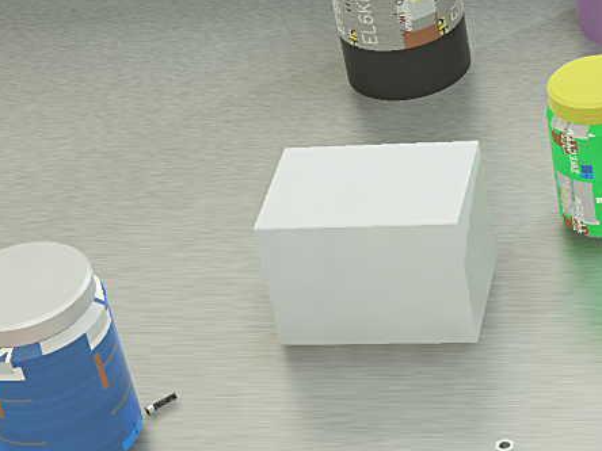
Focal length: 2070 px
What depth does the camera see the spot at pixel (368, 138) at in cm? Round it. 139
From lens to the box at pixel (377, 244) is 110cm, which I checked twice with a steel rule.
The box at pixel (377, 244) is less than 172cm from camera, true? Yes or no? yes
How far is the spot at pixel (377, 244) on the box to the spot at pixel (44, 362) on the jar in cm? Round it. 19
